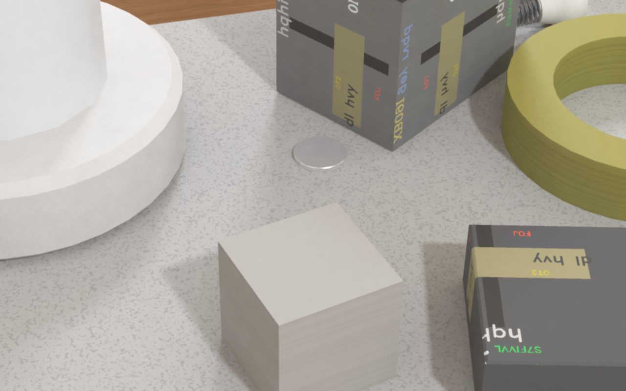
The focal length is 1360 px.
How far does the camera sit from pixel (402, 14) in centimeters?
50.4 centimeters
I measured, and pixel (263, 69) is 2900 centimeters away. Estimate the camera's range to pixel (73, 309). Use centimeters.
47.2 centimeters
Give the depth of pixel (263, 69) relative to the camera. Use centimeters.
Roughly 58.9 centimeters. The 2900 centimeters figure must have the wrong number or unit.
